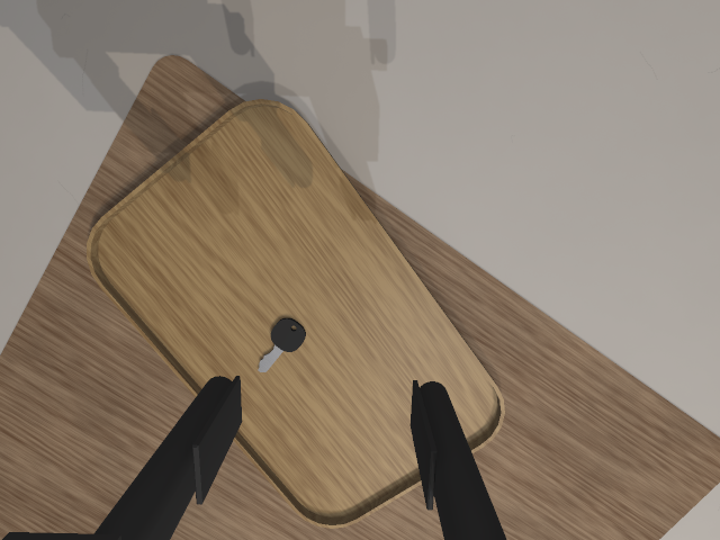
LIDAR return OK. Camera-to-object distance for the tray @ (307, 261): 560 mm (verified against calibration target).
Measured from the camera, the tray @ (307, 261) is 560 mm away.
